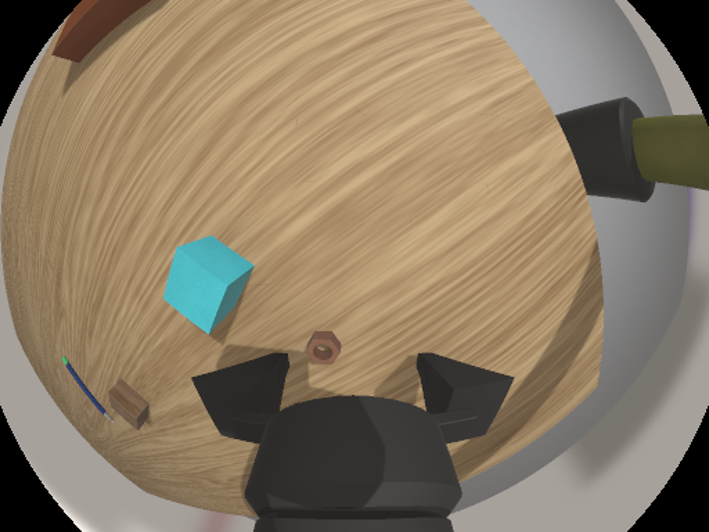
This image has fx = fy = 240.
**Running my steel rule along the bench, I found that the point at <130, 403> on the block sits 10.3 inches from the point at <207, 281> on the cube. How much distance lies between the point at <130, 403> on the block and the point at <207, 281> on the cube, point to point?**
Straight line: 10.3 inches.

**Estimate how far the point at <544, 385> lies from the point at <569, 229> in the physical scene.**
6.6 inches

